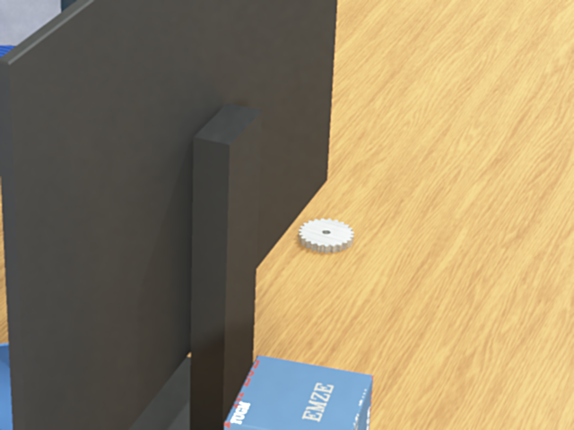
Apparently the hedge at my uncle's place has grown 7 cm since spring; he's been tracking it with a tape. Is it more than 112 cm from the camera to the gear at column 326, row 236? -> yes
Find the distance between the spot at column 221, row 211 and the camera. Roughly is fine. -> ~111 cm
